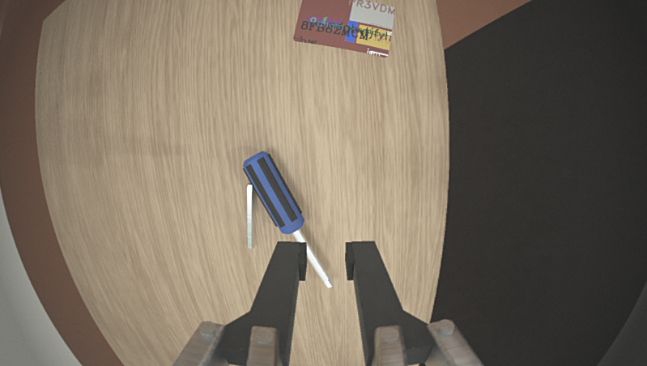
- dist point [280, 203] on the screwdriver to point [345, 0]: 0.19 metres.
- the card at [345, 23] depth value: 0.19 metres.
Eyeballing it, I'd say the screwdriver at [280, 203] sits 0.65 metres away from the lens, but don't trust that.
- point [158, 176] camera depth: 0.23 metres.
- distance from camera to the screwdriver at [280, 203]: 0.21 metres.
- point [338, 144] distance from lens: 0.22 metres.
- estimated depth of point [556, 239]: 0.36 metres.
